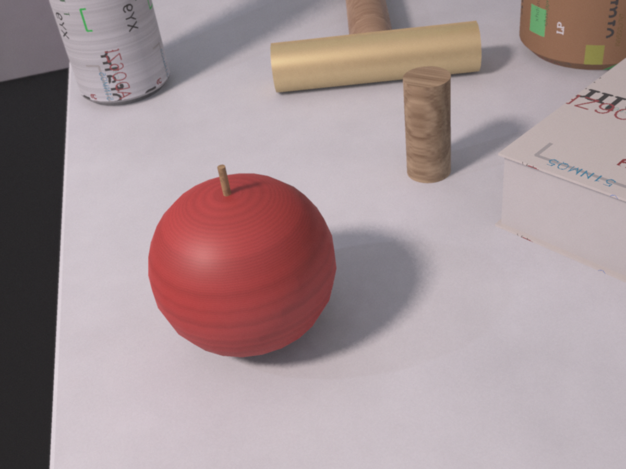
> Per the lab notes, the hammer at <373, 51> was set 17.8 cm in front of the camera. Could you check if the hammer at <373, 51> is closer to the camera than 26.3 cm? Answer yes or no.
Yes
